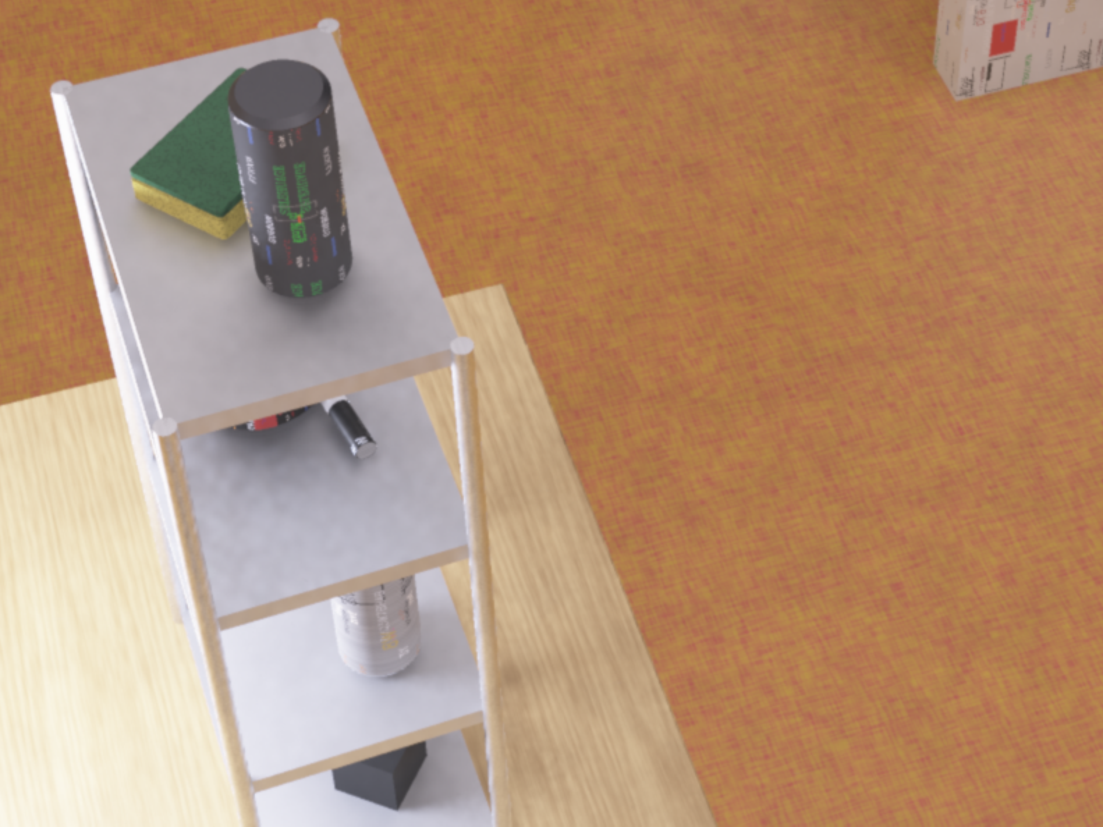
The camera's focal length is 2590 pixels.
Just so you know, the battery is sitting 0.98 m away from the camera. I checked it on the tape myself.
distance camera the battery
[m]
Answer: 0.98 m
